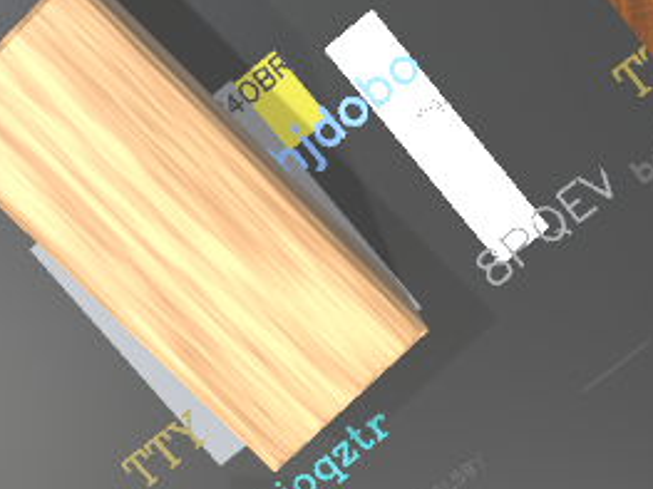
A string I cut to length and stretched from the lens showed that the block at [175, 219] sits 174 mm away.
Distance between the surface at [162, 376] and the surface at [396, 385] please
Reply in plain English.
I get 40 mm.

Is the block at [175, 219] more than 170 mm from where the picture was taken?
yes

